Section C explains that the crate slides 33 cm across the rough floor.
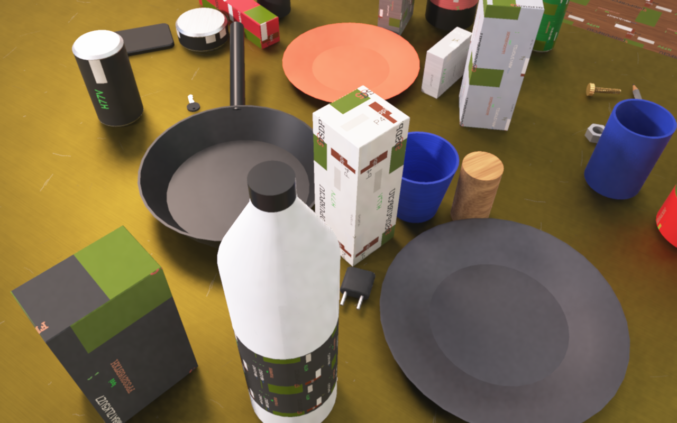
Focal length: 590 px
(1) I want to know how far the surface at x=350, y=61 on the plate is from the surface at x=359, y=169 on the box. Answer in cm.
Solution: Straight line: 43.4 cm.
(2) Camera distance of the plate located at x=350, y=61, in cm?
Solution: It's 96.3 cm away.
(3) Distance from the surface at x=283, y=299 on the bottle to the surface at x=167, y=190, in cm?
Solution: I'd say 43 cm.
